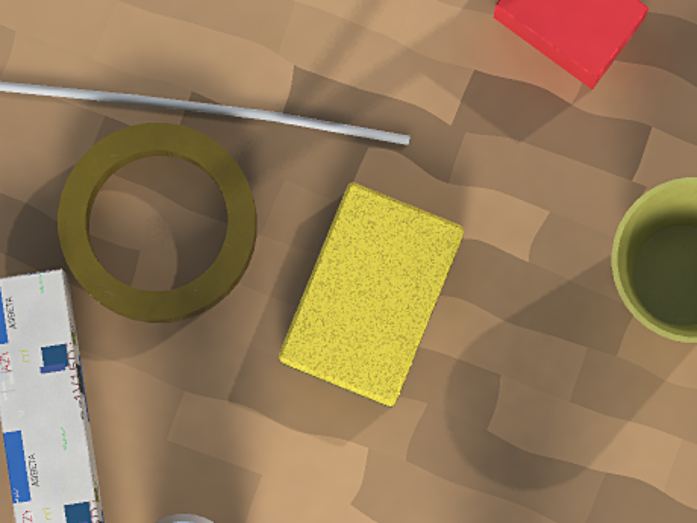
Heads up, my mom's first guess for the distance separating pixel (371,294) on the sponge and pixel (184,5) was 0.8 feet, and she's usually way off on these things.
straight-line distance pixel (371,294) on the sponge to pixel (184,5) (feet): 0.6
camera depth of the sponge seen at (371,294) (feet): 6.1
